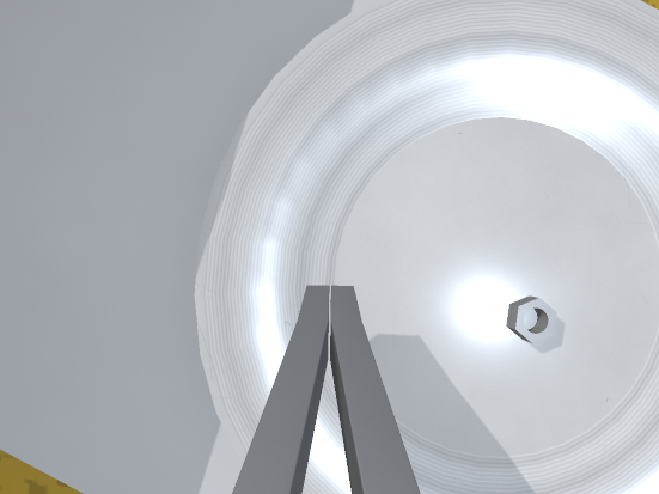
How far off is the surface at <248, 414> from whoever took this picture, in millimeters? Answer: roughly 170 mm
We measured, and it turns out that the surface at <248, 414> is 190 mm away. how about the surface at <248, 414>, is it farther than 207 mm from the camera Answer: nope
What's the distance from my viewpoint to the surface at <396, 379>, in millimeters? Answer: roughly 212 mm
